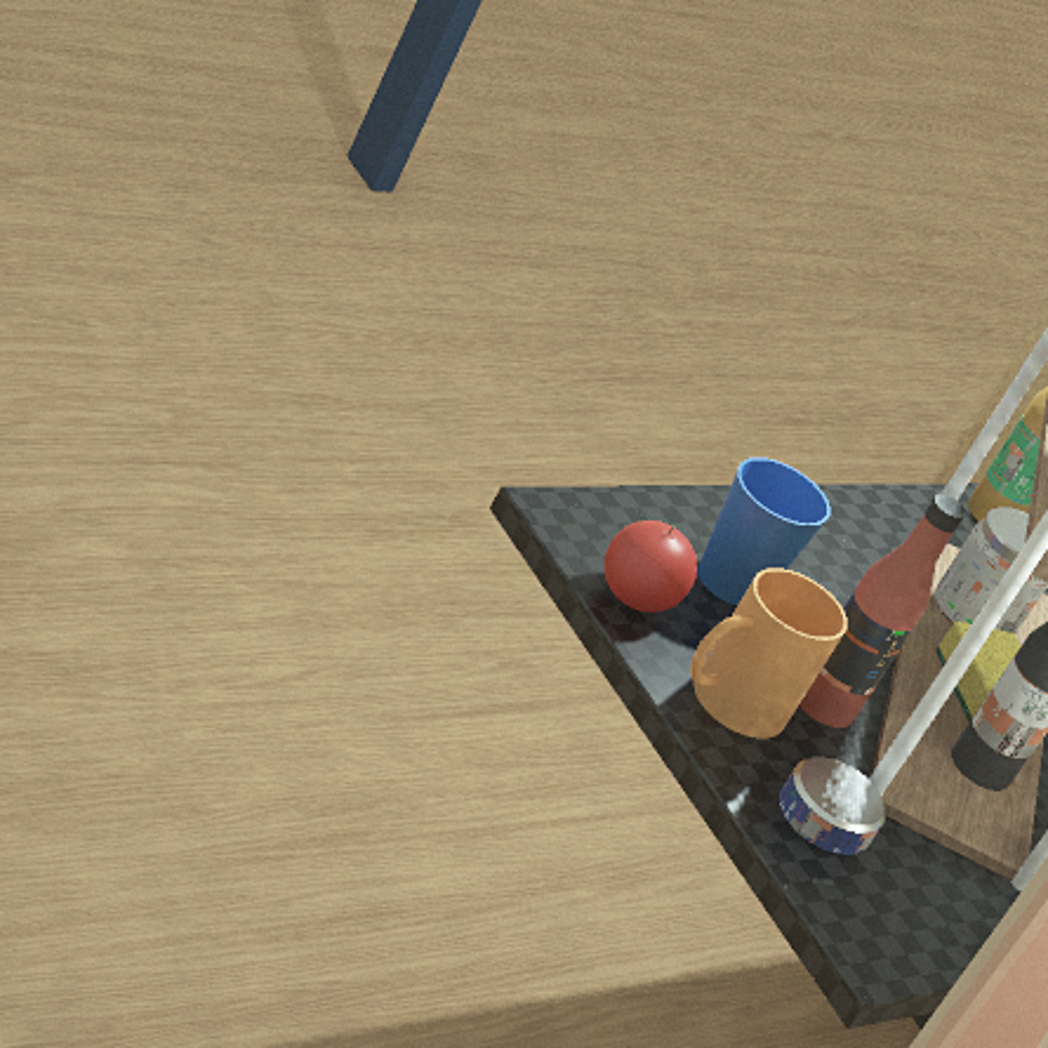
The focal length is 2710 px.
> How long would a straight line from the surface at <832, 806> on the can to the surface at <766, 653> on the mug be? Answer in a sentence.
Measured in 3D, the distance from the surface at <832, 806> on the can to the surface at <766, 653> on the mug is 0.5 feet.
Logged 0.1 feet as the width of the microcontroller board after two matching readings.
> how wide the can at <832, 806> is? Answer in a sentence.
Edge to edge, the can at <832, 806> spans 0.3 feet.
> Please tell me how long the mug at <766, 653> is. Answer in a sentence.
The true length of the mug at <766, 653>, not its pixel size, is 0.5 feet.
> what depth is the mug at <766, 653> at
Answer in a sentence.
The camera is separated from the mug at <766, 653> by 7.3 feet.
